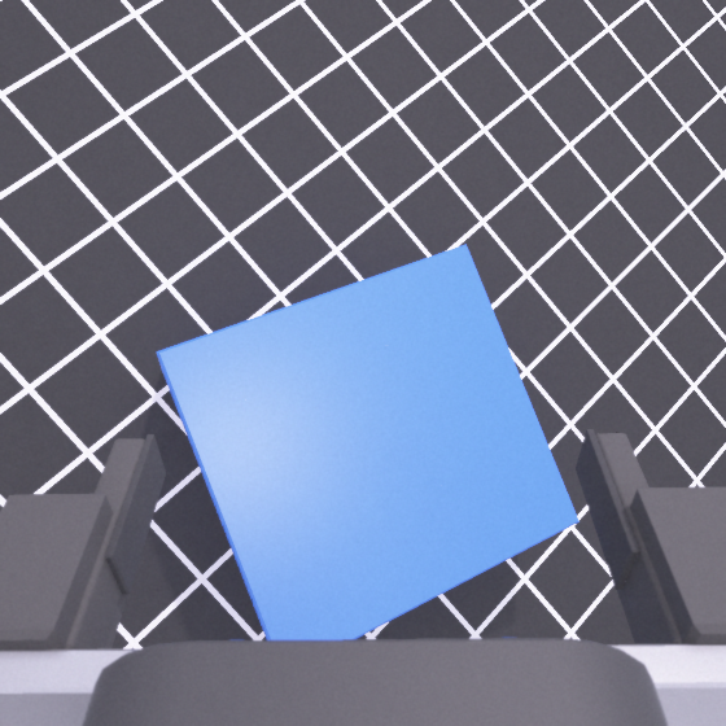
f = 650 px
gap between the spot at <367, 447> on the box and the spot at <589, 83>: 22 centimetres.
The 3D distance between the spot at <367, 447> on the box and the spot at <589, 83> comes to 22 centimetres.
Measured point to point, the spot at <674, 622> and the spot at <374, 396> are 13.7 centimetres apart.
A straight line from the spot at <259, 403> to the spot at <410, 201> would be 12.3 centimetres long.
